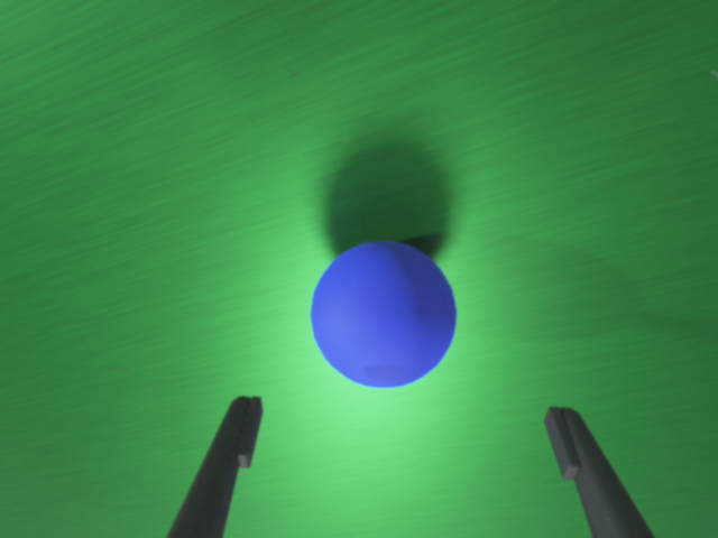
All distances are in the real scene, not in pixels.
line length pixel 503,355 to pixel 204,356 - 115 millimetres
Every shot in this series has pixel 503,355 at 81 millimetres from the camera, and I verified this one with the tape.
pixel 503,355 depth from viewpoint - 81 millimetres
